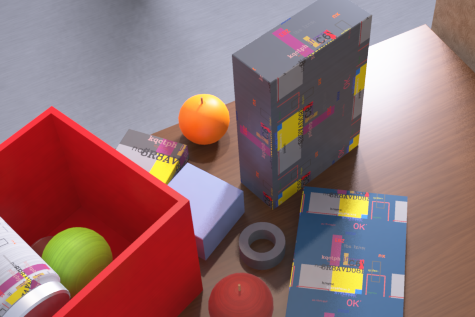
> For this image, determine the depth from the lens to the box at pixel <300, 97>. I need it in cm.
about 87.9 cm
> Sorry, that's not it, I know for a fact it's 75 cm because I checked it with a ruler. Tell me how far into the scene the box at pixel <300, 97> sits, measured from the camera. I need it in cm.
75 cm
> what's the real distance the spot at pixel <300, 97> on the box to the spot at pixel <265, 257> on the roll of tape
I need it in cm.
about 16.1 cm
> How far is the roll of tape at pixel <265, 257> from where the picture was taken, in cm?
about 78.8 cm
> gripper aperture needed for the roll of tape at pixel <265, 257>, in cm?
about 4.5 cm
